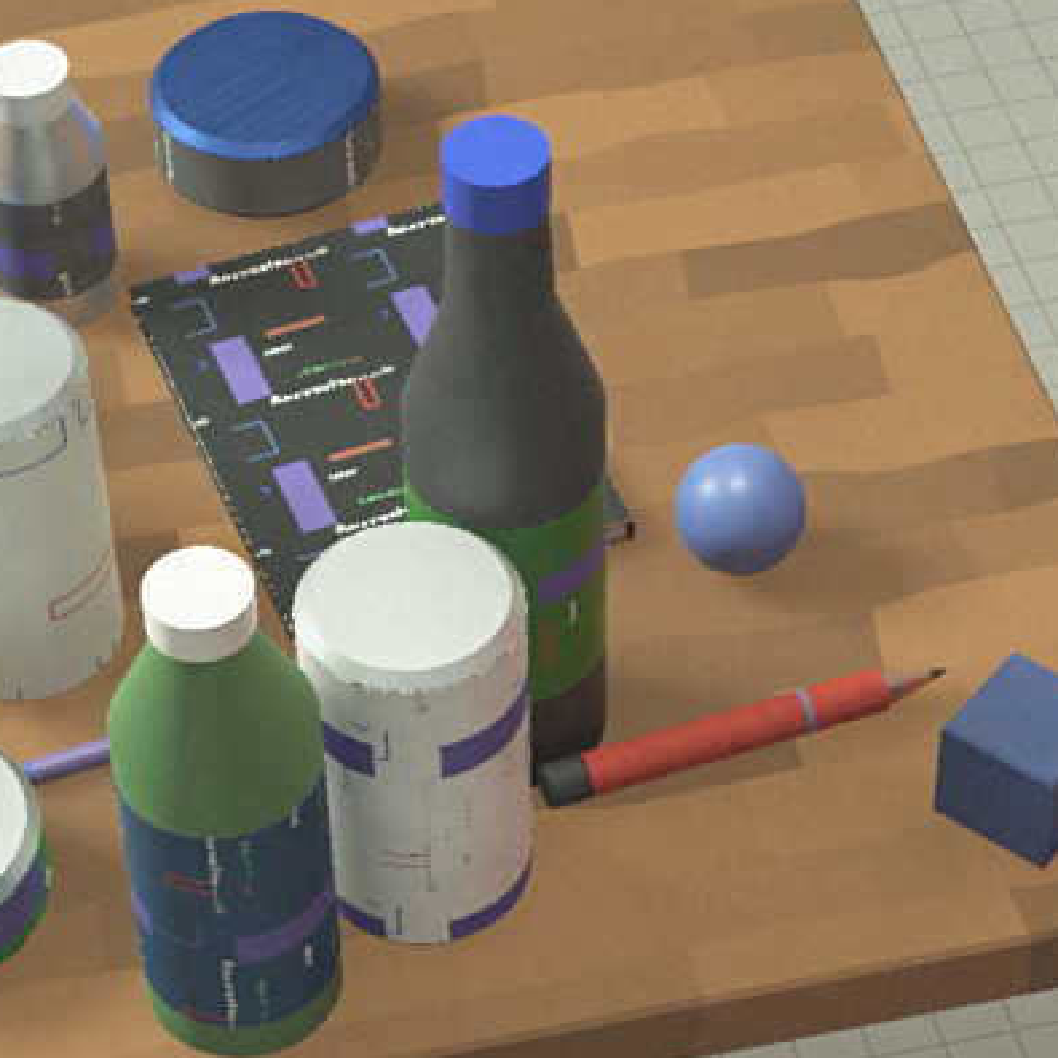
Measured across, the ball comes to 4.1 cm.
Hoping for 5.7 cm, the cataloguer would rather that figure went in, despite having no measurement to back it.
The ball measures 4.1 cm across.
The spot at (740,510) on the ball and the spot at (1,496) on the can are 23.9 cm apart.
